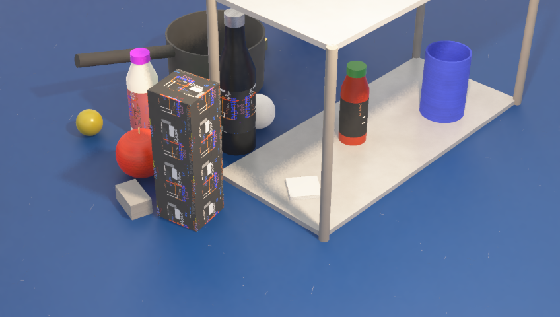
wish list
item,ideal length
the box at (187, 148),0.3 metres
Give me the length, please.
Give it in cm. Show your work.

Distance from the camera ≈ 132.5 cm
Opposite edges: (182, 70), (188, 227)
Size in the image = √((188 - 182)² + (227 - 70)²) = 157 px
Focal length ≈ 970 px
Physical size = distance from the camera × size in the image / focal length = 132.5 × 157 / 970 = 21.4 cm
